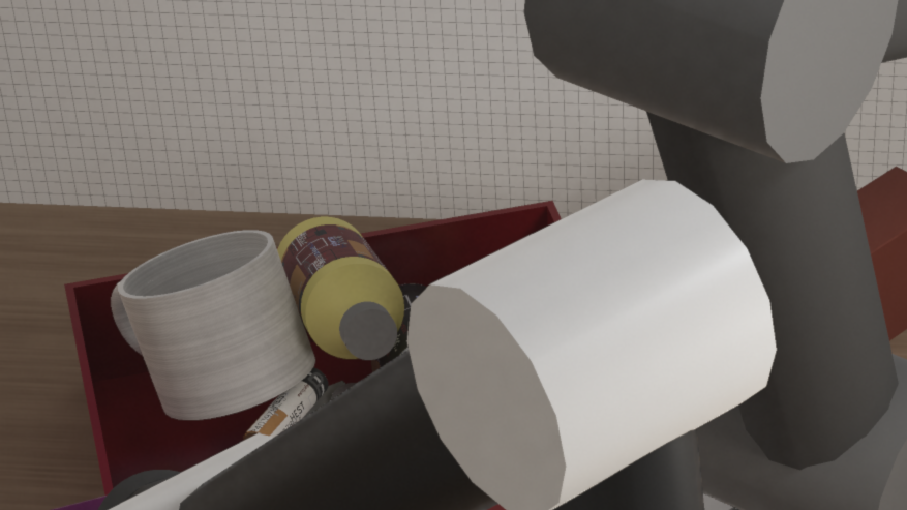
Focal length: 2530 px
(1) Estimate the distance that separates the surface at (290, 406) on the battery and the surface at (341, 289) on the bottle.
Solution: 0.07 metres.
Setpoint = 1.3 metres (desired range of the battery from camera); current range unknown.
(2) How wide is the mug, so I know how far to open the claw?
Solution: 0.09 metres.
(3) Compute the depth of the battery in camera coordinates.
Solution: 1.42 metres.
